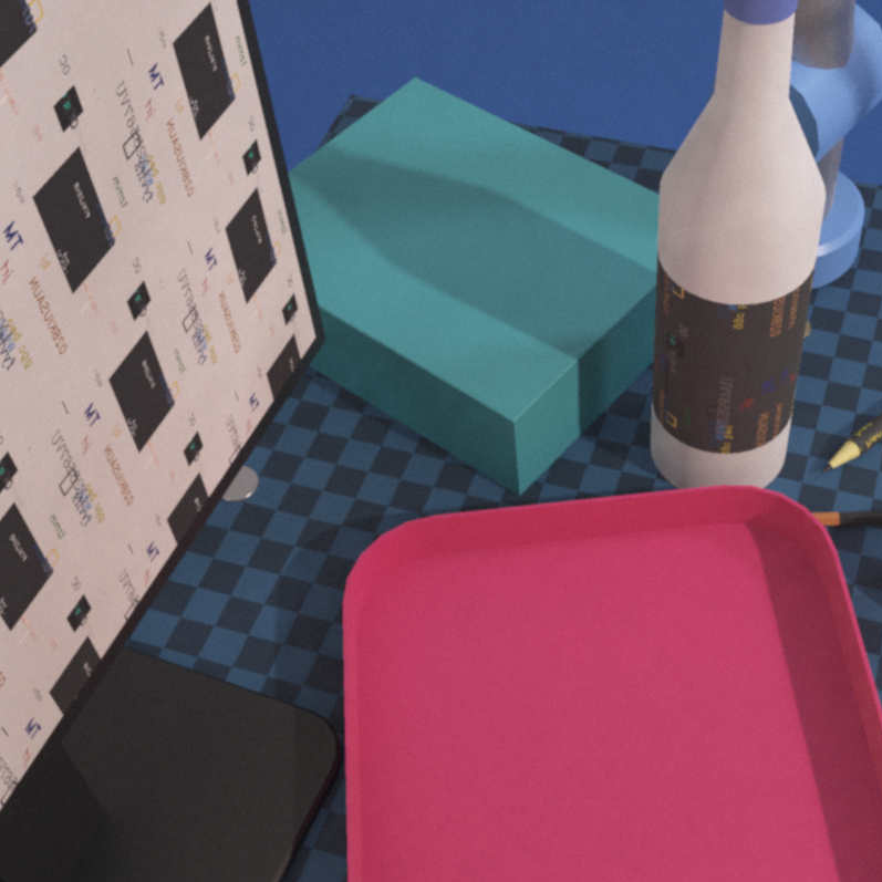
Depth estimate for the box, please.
79.3 cm.
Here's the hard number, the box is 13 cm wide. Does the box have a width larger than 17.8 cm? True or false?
False.
